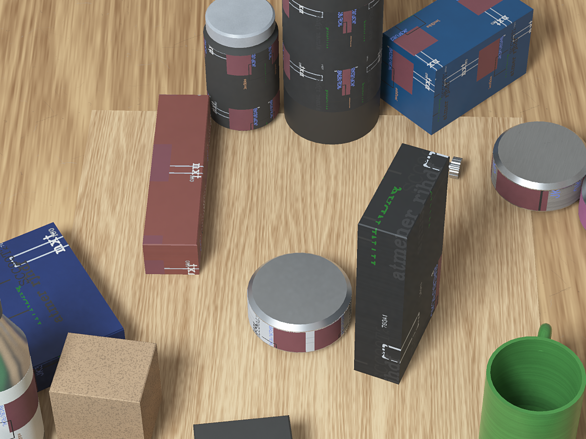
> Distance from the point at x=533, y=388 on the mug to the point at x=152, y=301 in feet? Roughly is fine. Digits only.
1
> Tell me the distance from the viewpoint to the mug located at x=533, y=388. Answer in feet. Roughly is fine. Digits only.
4
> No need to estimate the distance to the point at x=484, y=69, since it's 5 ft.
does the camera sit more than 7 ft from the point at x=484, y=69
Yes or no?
no
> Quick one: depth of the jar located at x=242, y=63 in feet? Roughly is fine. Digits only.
5
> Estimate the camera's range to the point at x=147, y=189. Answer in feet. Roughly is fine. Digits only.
5
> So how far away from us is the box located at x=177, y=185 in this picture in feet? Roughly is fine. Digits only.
5
